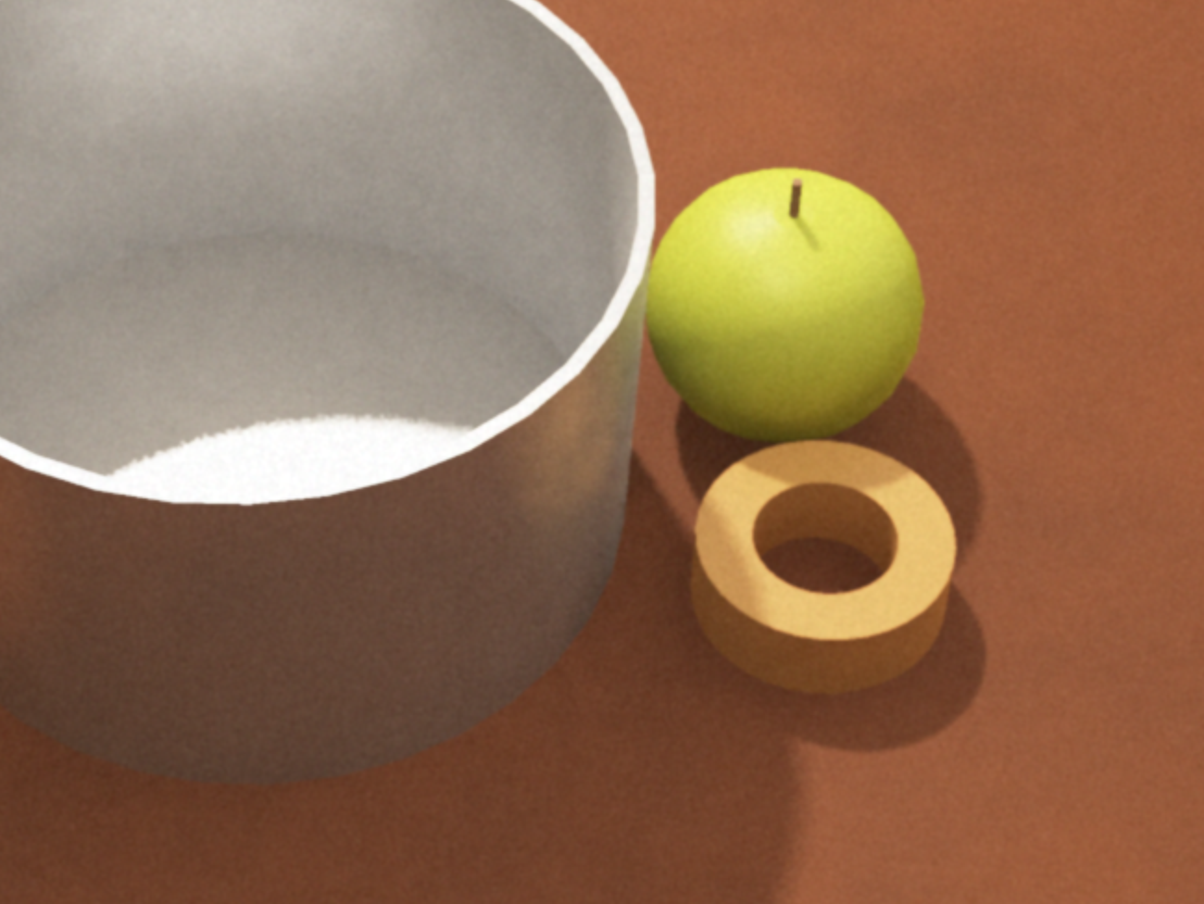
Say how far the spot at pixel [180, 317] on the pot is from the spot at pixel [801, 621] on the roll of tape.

about 6.9 inches

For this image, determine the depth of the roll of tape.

about 28.2 inches

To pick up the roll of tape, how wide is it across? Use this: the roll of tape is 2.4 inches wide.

2.4 inches

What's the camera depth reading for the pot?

about 34.3 inches

